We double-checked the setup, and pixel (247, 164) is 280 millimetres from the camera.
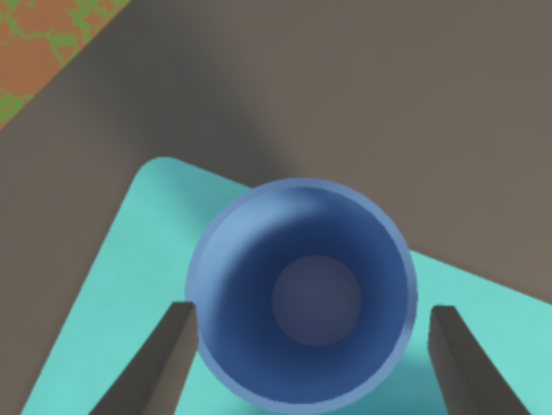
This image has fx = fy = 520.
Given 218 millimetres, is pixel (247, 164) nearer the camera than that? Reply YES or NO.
NO
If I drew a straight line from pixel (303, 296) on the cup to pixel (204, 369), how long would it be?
61 millimetres
